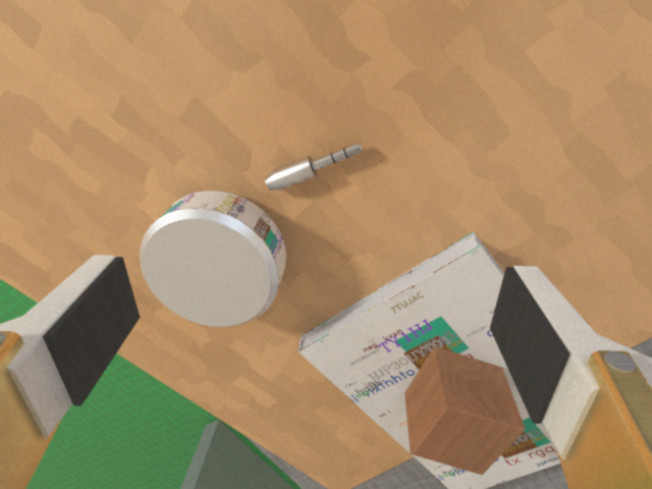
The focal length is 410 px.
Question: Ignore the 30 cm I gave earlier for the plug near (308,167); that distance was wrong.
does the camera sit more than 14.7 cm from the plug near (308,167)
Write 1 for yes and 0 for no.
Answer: 1

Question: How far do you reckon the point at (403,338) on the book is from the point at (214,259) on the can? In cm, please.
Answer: 13.5 cm.

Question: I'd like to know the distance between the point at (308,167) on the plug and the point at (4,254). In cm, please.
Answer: 23.6 cm.

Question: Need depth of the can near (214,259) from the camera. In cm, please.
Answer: 23.7 cm.

